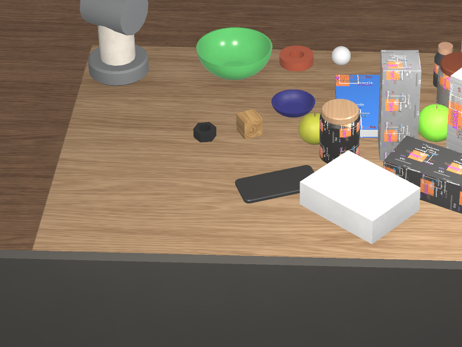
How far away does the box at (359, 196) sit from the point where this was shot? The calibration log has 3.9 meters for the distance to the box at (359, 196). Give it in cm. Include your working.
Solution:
Distance ≈ 390.0 cm (given)
There's nothing to calculate: the depth is 390.0 cm.
